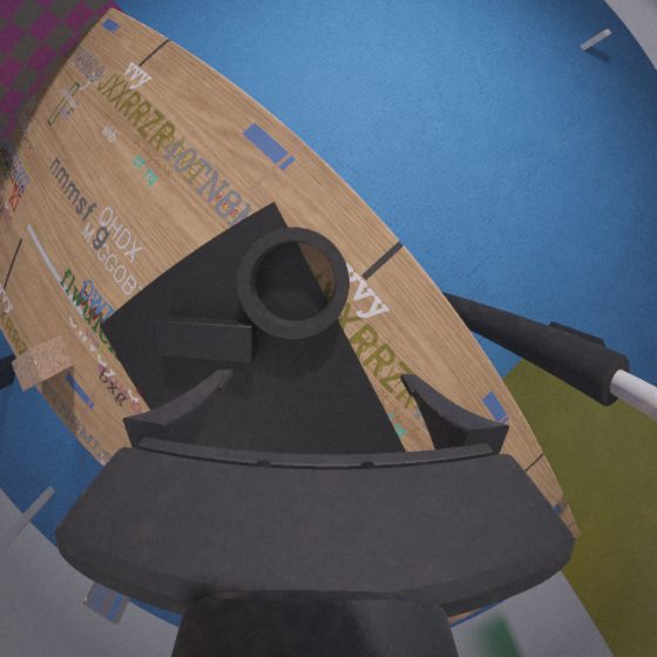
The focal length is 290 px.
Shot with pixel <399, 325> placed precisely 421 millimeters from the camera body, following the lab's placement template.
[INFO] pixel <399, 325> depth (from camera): 421 millimeters
